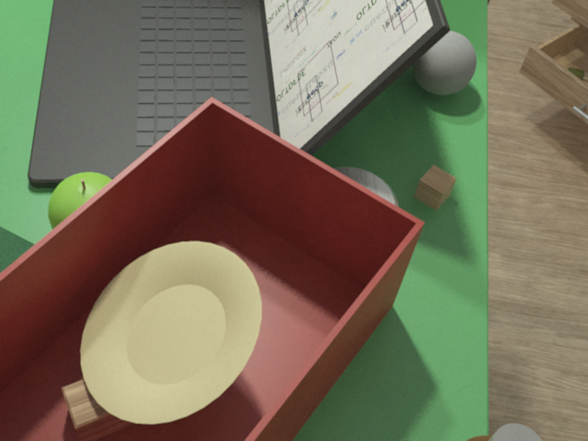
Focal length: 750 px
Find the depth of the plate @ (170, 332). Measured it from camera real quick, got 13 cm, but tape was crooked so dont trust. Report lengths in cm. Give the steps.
Actual span: about 14.0 cm
Edges: (99, 404), (242, 260)
Span in the image = sqrt((242 - 99)^2 + (404 - 260)^2) = 203 px
Distance = focal length * actual span / span in the image = 750 * 14.0 / 203 = 51.7 cm
